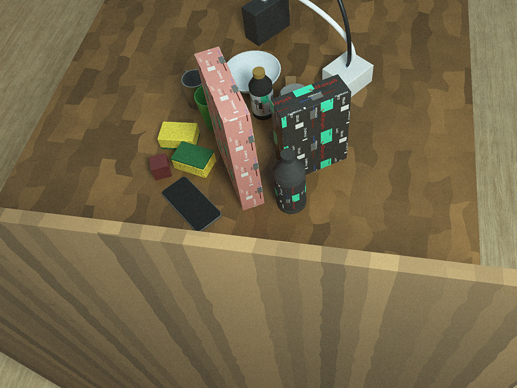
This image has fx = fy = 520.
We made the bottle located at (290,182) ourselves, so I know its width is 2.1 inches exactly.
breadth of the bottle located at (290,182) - 2.1 inches
